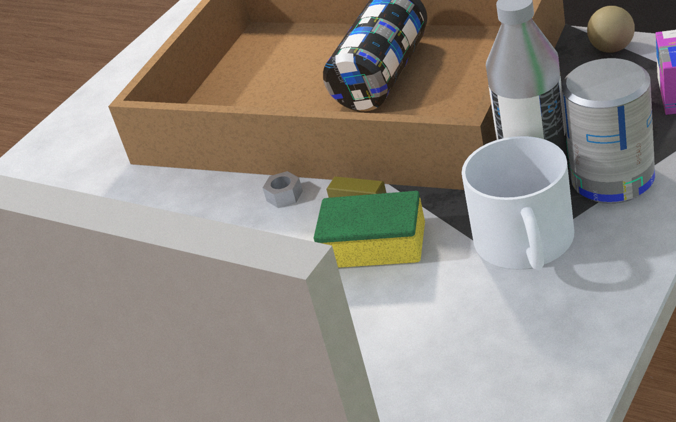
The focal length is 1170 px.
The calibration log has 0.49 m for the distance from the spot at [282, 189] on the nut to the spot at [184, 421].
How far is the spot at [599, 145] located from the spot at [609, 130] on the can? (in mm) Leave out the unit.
16
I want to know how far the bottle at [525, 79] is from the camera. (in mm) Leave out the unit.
816
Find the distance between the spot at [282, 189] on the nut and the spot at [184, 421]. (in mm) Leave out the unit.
490
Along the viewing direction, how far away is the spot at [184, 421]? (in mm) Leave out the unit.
458
